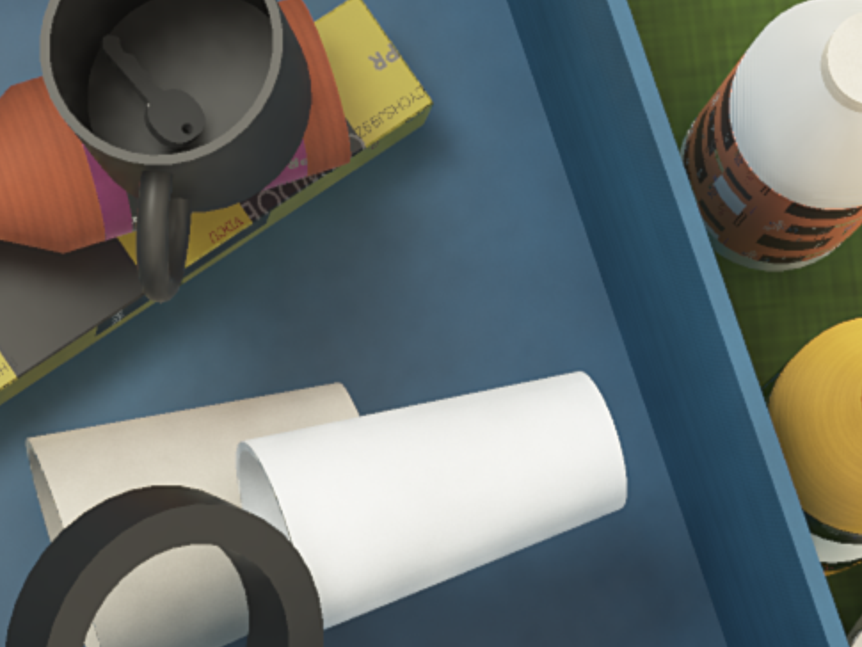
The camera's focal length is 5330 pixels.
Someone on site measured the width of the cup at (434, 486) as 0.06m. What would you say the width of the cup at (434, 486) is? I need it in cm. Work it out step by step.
Real span ≈ 6.0 cm, as given
Answer: 6.0 cm
